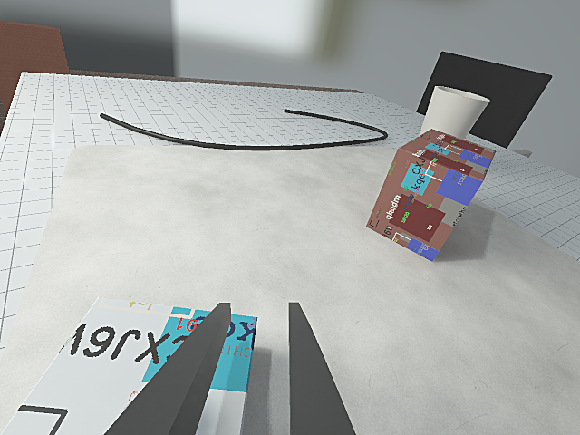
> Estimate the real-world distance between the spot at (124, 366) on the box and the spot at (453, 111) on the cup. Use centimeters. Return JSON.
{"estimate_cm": 40.6}
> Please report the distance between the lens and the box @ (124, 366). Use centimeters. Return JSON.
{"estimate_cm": 10.4}
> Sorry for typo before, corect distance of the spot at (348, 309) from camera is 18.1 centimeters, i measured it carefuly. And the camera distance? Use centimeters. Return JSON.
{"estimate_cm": 18.1}
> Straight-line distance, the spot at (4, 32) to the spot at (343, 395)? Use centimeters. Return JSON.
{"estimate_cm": 267.5}
